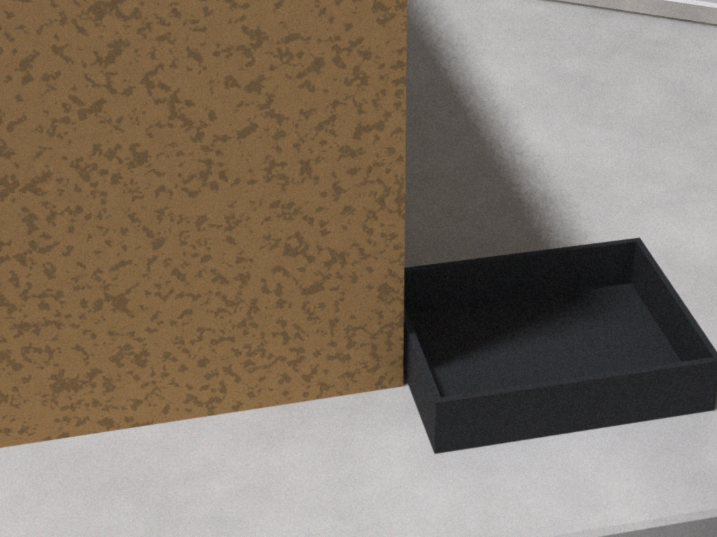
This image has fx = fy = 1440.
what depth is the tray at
Depth: 58.4 cm.
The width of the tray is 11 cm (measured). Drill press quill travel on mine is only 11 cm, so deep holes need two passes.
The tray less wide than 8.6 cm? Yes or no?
no
